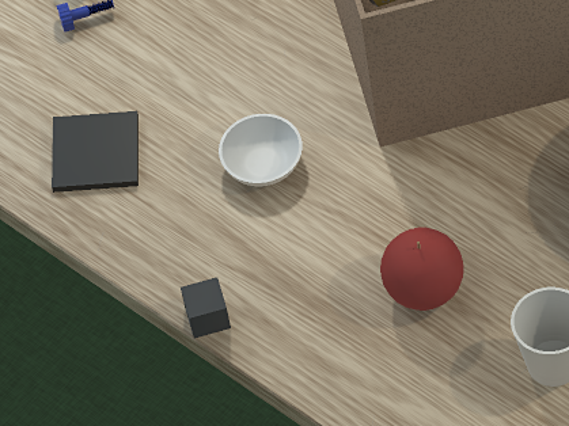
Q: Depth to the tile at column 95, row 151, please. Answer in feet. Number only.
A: 13.4
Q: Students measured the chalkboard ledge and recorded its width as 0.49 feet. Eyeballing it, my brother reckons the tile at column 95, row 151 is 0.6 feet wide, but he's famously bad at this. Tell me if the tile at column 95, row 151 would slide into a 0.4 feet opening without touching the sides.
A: yes
